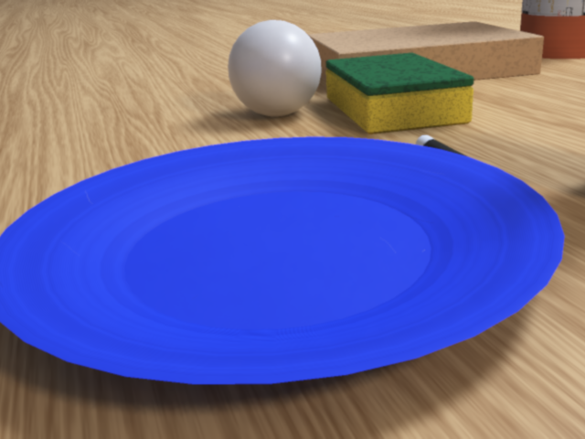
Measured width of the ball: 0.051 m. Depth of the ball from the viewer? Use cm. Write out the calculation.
Actual size = 5.1 cm (as stated)
Opposite edges: (228, 68), (320, 68)
Size in pixels = 320 - 228 = 92 px
Focal length ~ 630 px
Depth = focal length * actual size / size in pixels = 630 * 5.1 / 92 = 34.9 cm
